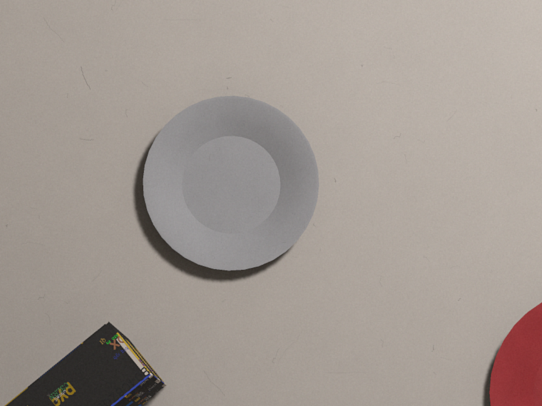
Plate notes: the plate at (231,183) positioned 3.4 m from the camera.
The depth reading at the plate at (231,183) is 3.4 m.
